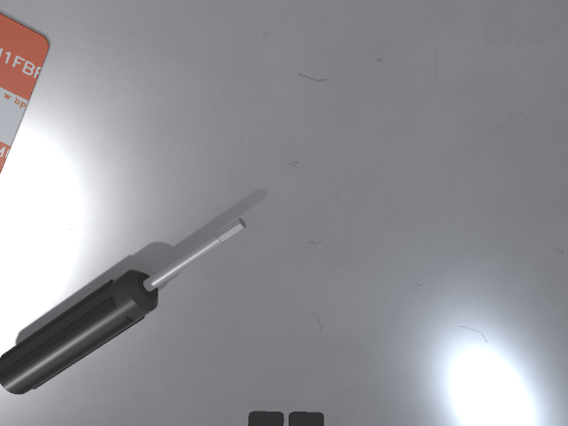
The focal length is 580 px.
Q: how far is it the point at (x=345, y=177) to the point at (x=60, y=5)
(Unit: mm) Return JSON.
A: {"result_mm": 104}
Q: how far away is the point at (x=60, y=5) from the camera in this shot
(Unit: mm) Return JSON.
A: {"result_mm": 169}
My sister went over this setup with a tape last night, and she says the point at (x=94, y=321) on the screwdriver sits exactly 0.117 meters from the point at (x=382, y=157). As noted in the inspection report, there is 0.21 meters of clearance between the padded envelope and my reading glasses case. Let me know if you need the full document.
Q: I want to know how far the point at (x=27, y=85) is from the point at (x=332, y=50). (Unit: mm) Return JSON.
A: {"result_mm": 95}
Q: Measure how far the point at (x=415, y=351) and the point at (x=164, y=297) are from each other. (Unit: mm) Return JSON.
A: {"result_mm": 106}
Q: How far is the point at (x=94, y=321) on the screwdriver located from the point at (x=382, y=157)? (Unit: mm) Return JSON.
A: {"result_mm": 117}
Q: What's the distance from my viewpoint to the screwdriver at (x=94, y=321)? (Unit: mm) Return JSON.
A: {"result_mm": 206}
